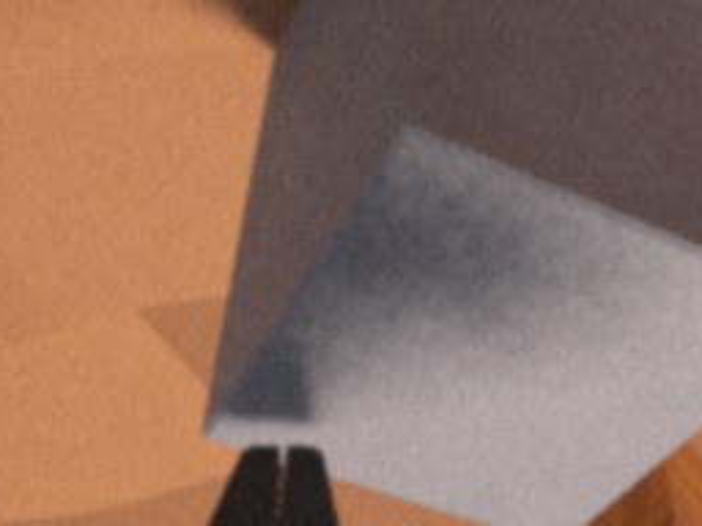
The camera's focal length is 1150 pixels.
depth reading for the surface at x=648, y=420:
0.111 m
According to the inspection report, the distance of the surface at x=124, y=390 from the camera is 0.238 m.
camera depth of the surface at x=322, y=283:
0.106 m
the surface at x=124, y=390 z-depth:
0.238 m
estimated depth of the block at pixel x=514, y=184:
0.096 m
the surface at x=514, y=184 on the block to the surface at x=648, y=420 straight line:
0.036 m
